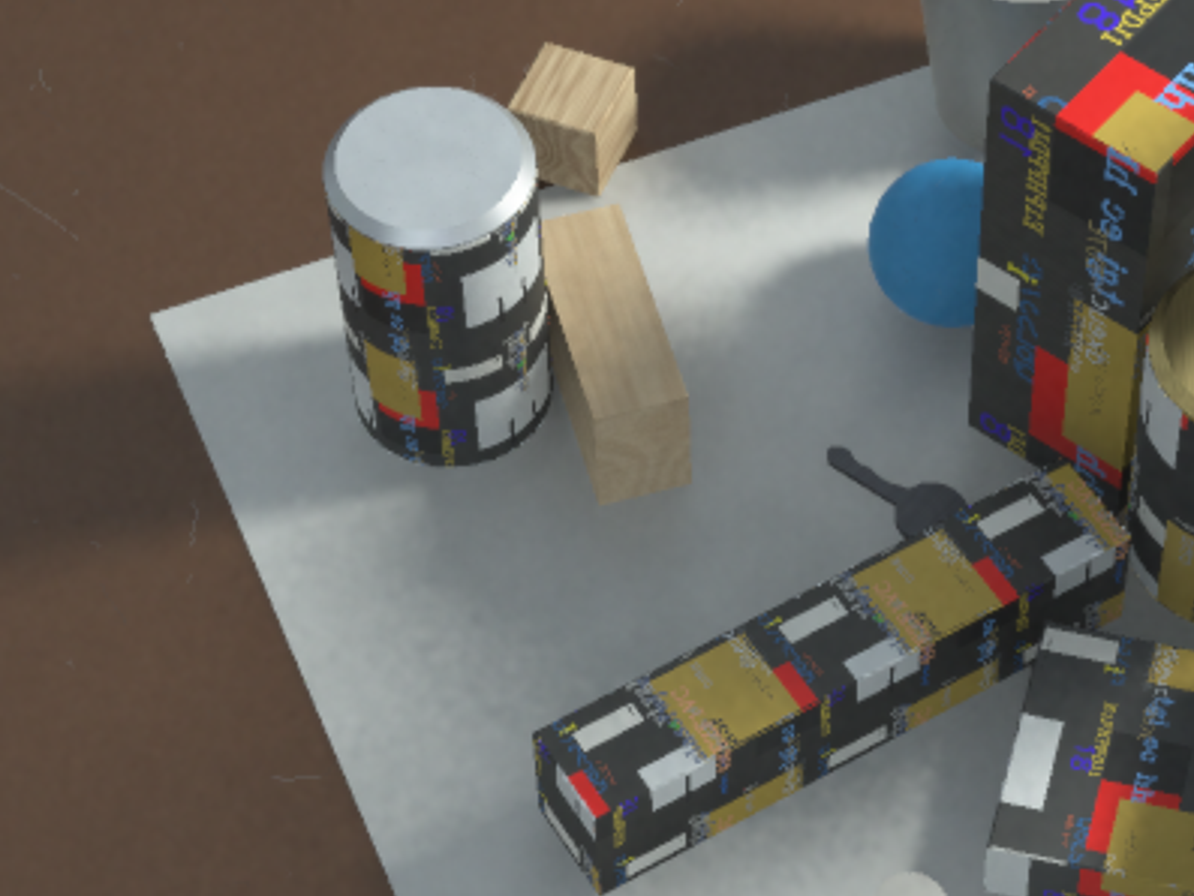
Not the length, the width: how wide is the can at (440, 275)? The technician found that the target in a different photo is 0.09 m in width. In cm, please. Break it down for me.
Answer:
Distance from the camera: about 124.6 cm
Edges: (340, 290), (543, 265)
Size in the image = sqrt((543 - 340)^2 + (290 - 265)^2) = 205 px
Focal length: about 3970 px
Physical size = distance from the camera * size in the image / focal length = 124.6 * 205 / 3970 = 6.4 cm
